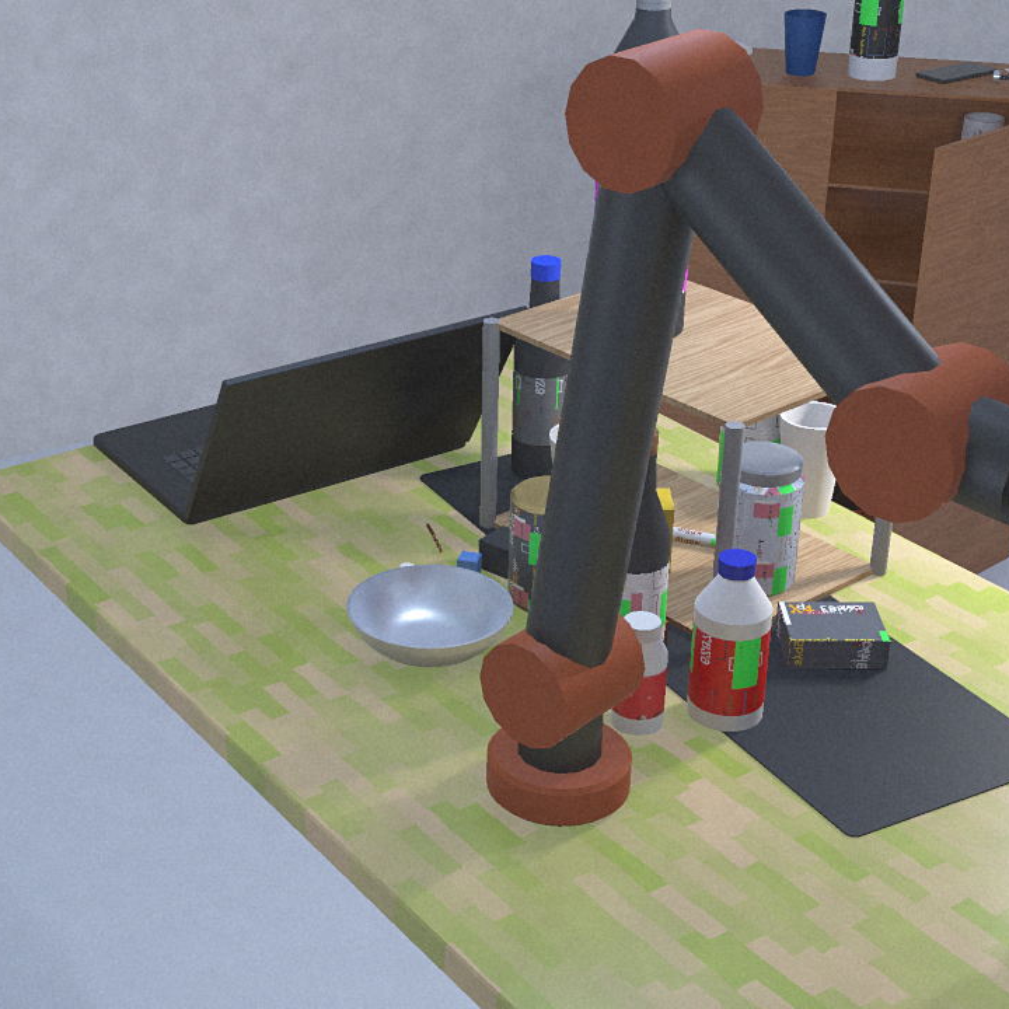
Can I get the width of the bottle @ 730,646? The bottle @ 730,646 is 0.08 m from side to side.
0.08 m
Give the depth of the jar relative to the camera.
2.24 m
